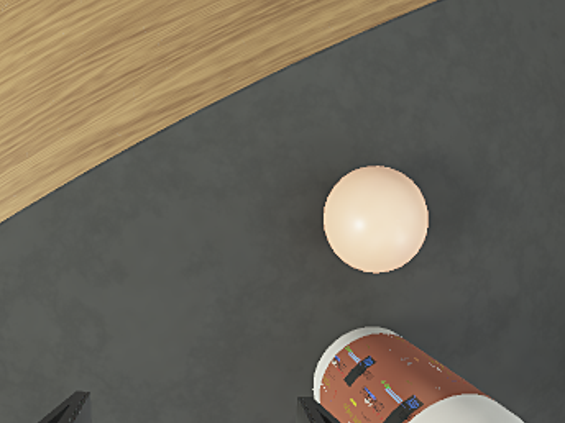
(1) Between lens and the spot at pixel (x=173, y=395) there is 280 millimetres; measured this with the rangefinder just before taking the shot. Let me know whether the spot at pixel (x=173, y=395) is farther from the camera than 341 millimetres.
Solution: No.
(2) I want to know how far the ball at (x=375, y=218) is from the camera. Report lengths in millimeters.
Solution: Approximately 242 millimetres.
